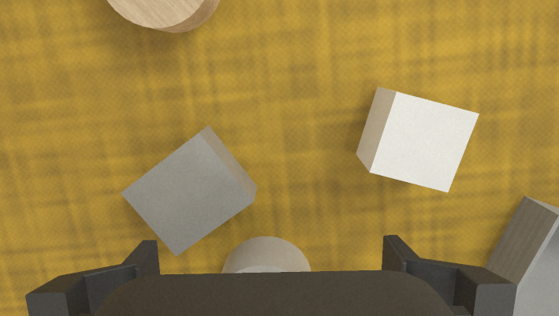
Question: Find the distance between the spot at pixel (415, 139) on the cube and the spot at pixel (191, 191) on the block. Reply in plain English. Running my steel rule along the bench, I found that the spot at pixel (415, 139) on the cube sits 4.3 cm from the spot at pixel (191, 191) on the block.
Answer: You said it's 4.3 cm.

